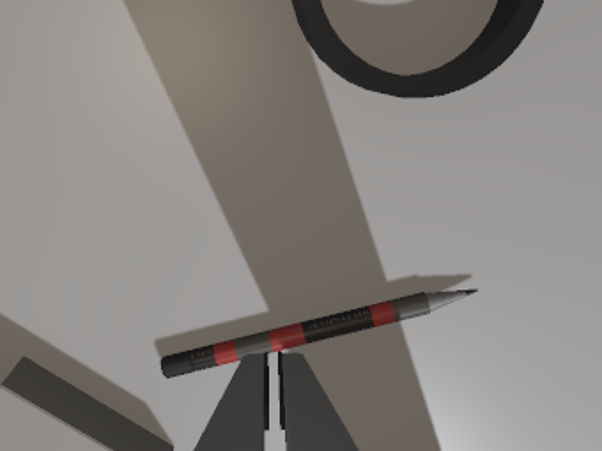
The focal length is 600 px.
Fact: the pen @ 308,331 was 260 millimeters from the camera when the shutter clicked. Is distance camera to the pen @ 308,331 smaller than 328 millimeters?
yes

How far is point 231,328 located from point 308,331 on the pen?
It comes to 36 millimeters.

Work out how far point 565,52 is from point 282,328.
163 millimeters

